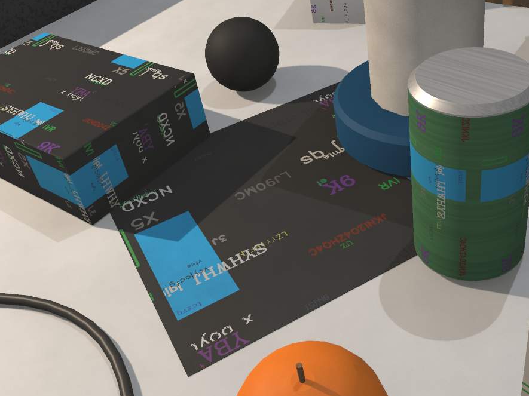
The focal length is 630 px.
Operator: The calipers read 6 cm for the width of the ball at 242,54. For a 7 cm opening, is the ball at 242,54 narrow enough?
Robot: Yes.
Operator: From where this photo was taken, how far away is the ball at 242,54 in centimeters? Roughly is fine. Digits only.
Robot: 50
